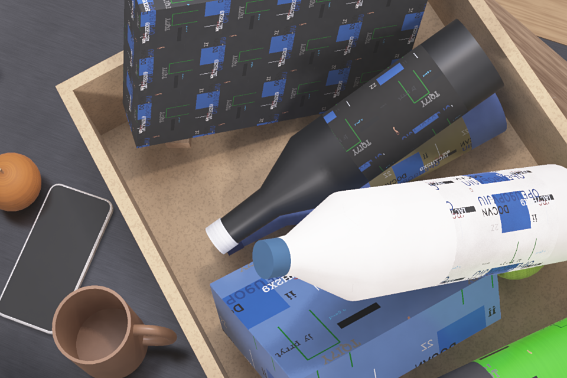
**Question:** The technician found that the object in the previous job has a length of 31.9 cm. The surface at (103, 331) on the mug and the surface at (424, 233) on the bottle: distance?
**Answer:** 40.5 cm

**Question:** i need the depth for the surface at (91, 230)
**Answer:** 125.3 cm

